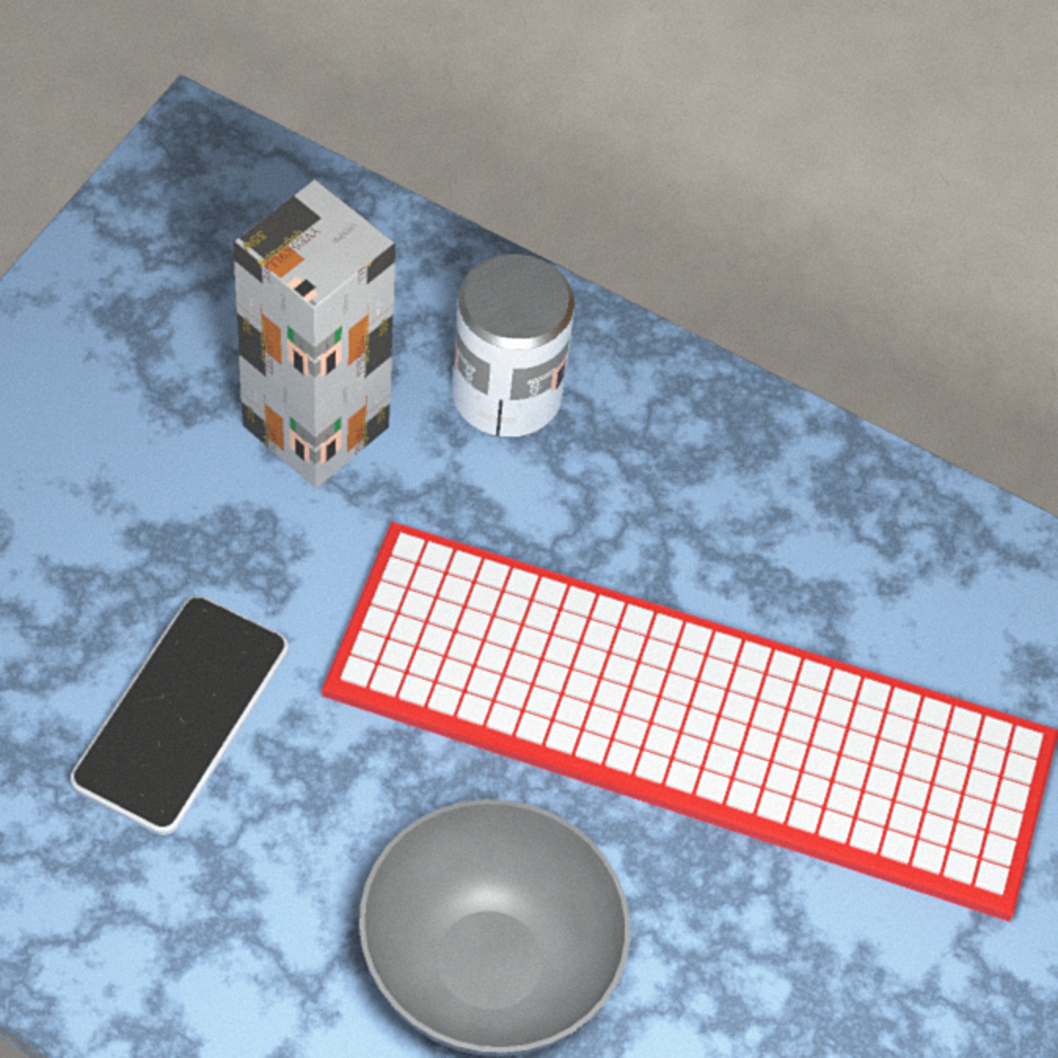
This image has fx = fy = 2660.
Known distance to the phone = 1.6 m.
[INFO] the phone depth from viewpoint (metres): 1.6
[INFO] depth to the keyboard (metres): 1.59
